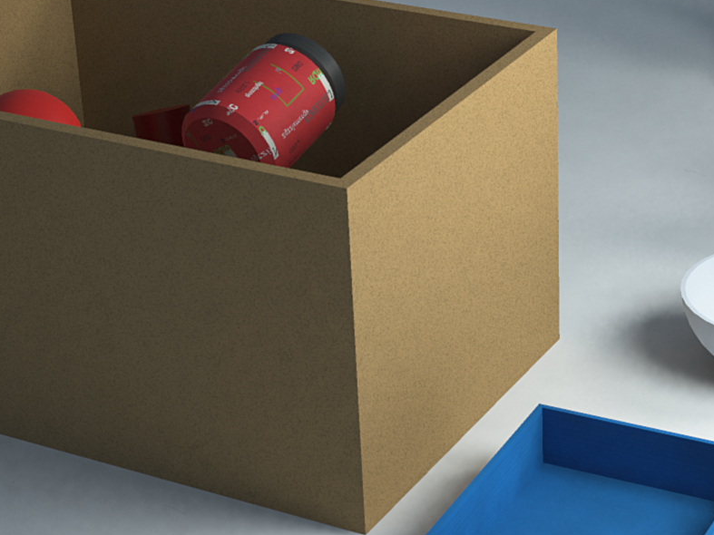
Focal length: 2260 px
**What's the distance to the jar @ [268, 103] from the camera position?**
1.39 m

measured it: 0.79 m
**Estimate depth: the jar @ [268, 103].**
0.79 m

